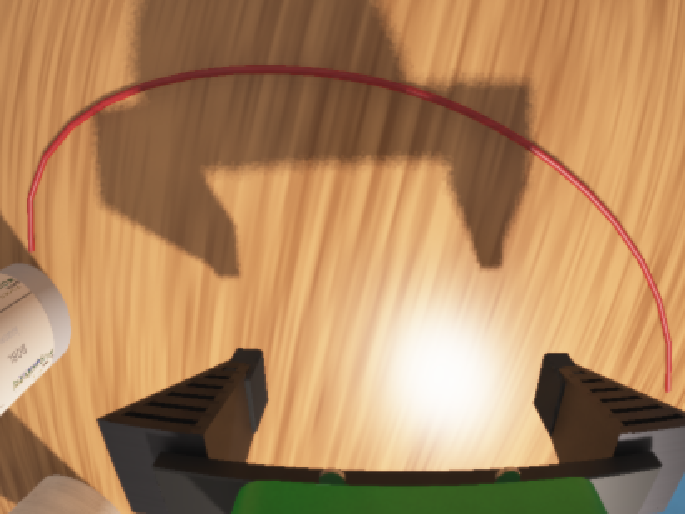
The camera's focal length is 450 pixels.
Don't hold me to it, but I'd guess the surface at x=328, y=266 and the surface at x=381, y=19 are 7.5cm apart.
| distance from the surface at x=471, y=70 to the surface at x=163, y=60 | 11cm |
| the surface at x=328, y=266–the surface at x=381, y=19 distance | 9.1cm |
